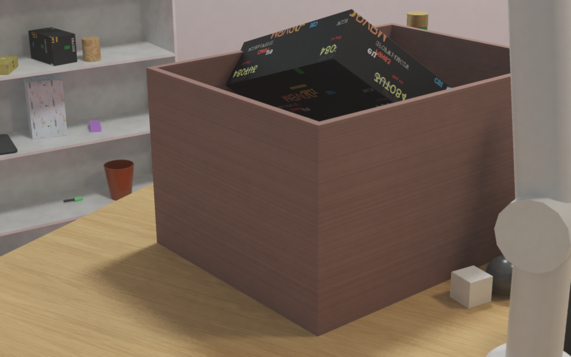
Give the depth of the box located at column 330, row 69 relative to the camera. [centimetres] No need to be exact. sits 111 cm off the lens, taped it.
111 cm
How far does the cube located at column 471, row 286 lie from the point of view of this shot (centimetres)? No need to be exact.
109 cm
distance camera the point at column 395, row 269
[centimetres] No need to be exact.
110 cm
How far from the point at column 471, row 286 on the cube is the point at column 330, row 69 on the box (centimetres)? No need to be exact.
30 cm
